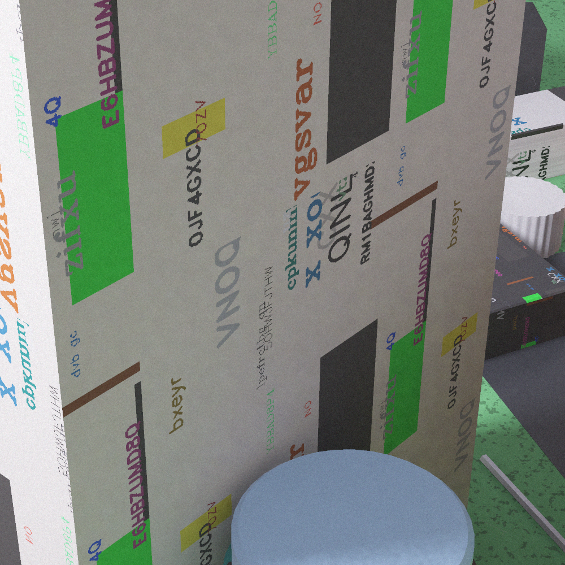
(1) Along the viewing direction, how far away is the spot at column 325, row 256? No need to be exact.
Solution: 15 inches
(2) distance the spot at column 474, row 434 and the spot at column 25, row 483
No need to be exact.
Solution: 9 inches
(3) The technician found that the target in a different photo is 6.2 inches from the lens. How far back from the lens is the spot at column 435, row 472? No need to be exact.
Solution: 20 inches
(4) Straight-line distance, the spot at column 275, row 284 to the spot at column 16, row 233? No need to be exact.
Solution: 4 inches
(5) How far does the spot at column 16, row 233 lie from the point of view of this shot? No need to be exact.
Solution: 12 inches
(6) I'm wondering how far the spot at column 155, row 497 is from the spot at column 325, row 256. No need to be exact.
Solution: 3 inches
